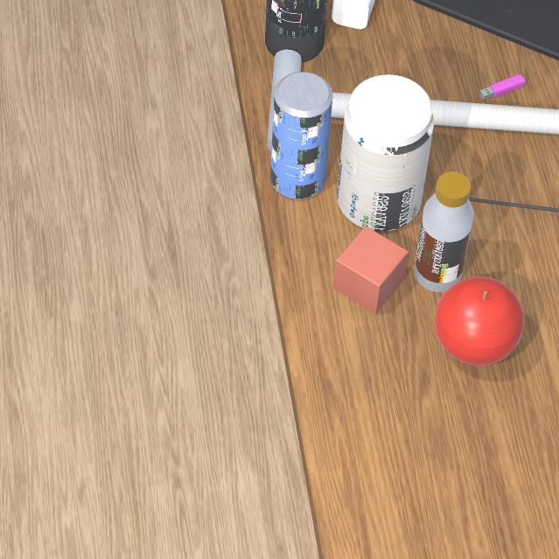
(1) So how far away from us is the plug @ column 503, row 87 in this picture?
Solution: 1.91 m
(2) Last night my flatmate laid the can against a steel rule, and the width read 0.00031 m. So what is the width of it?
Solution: Roughly 0.05 m. The 0.00031 m figure must have the wrong number or unit.
